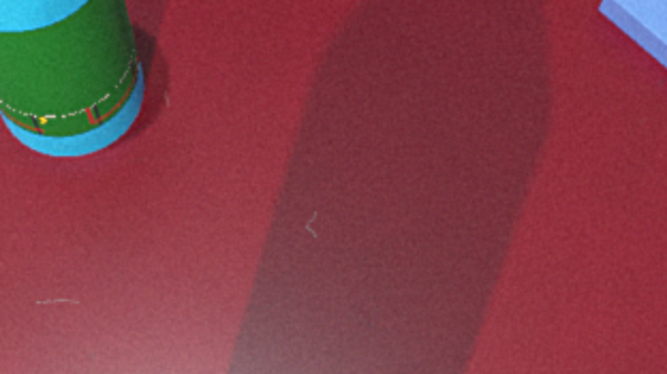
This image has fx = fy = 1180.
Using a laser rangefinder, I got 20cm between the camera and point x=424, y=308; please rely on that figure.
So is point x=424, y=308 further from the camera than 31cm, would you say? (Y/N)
N
